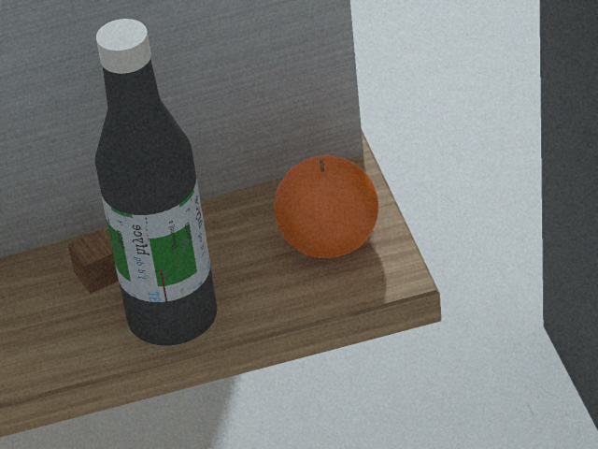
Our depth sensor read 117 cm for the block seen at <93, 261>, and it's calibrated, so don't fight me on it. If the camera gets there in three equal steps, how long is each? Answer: 39 cm
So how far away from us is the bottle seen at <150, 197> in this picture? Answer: 107 cm
